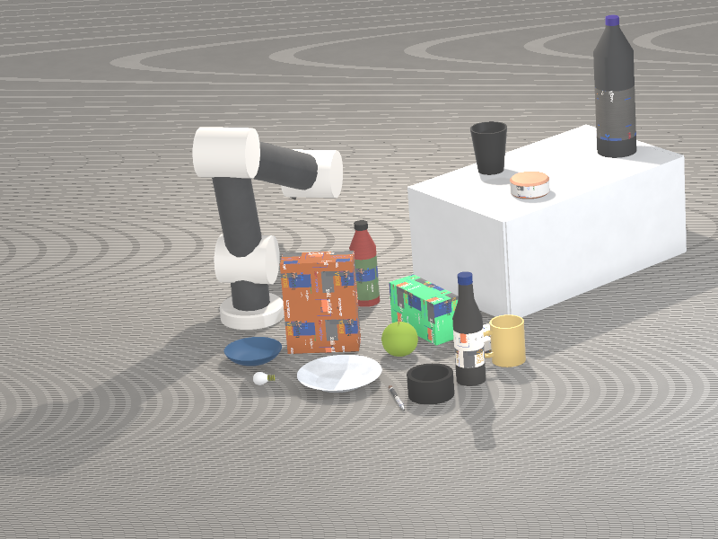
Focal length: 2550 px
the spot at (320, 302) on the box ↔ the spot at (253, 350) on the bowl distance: 0.6 ft.
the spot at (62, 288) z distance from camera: 18.9 ft.
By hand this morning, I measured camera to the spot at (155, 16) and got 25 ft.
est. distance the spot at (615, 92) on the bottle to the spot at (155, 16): 8 ft.
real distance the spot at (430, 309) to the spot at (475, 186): 1.2 ft.
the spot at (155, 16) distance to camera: 25 ft.
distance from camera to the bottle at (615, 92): 18 ft.
